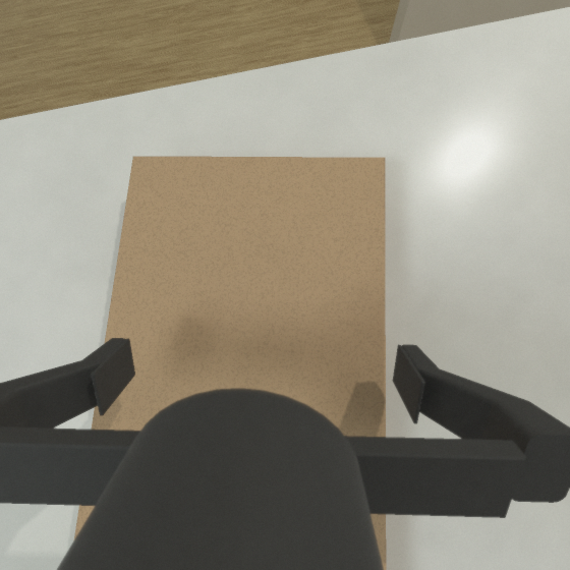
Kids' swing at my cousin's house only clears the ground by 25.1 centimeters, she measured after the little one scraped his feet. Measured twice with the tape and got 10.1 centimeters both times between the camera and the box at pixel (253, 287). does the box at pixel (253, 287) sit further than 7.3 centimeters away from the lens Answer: yes
